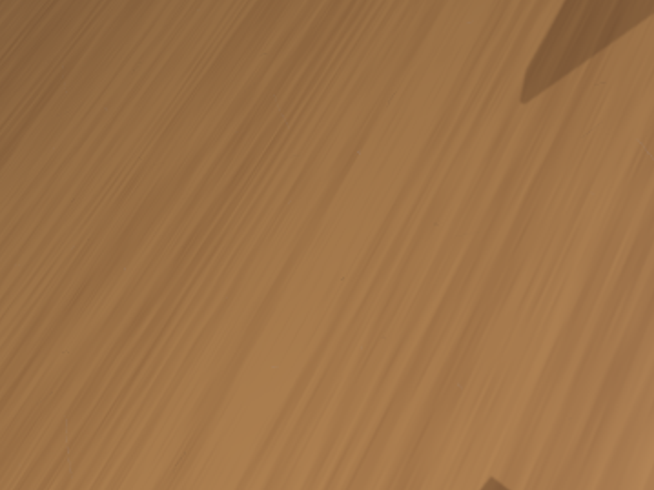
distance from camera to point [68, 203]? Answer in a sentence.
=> The camera is separated from point [68, 203] by 47.2 cm.
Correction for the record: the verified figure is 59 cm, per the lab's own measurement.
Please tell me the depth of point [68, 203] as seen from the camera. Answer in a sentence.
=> The distance from the camera to point [68, 203] is 59 cm.
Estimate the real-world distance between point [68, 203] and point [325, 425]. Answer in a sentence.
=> The direct distance between point [68, 203] and point [325, 425] works out to 31.5 cm.
